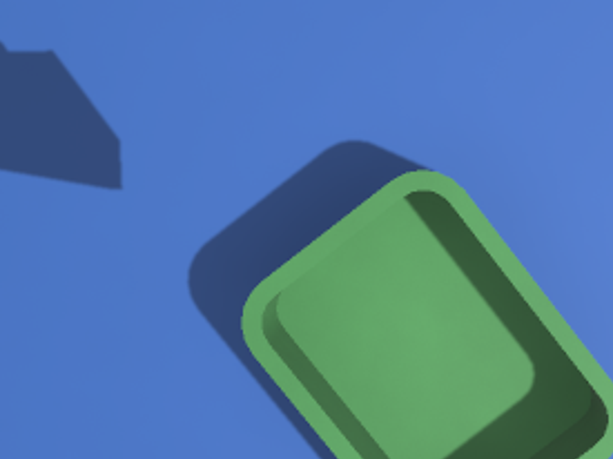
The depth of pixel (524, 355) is 38 cm.
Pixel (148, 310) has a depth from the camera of 39 cm.
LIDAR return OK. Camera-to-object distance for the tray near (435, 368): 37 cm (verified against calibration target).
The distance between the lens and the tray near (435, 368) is 37 cm.
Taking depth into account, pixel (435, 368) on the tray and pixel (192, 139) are 12 cm apart.
